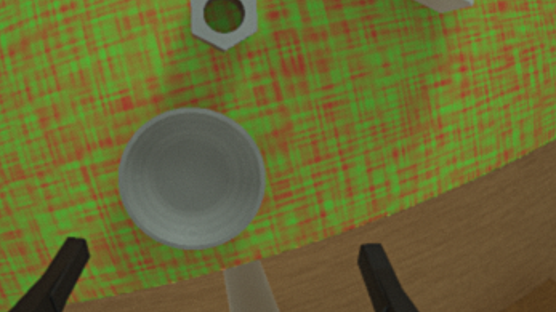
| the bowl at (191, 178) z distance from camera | 23.9 cm |
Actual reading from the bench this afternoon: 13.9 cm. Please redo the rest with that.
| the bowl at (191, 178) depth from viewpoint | 13.9 cm |
